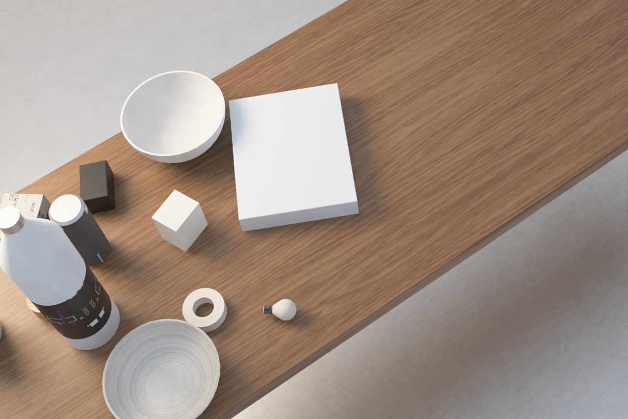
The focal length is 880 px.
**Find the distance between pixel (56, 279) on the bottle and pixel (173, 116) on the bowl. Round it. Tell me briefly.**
About 18 inches.

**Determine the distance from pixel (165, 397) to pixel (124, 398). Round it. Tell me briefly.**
Roughly 2 inches.

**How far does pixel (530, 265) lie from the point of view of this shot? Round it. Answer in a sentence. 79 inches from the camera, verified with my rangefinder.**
The stated value is 79 inches.

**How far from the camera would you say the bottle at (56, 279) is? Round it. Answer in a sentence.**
The depth is 44 inches.

